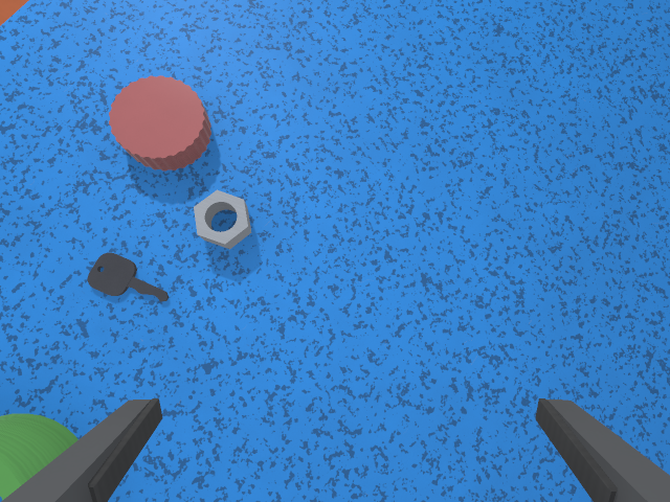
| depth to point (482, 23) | 295 mm |
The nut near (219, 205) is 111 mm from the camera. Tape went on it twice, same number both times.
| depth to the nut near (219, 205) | 111 mm |
